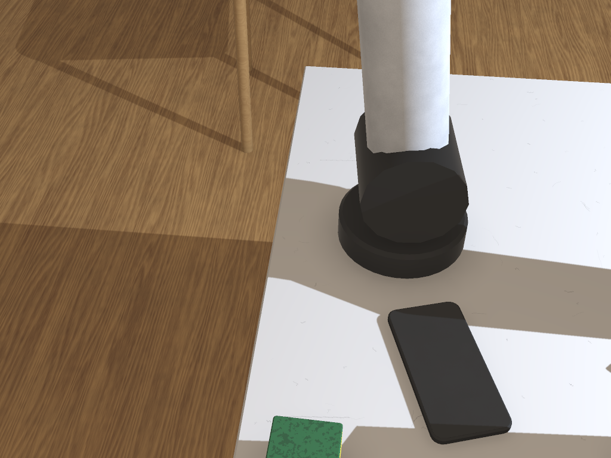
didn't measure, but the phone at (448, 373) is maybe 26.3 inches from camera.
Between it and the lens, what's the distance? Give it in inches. roughly 29.1 inches
